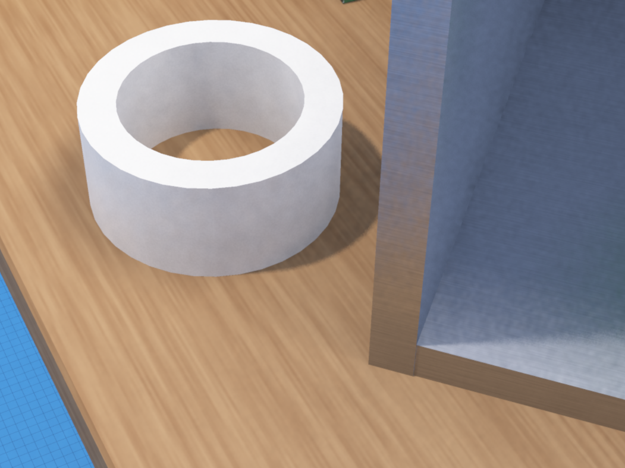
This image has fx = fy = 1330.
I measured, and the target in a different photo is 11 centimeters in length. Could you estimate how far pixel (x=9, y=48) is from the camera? 63.4 centimeters or so.
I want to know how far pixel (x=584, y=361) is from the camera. That's 47.8 centimeters.
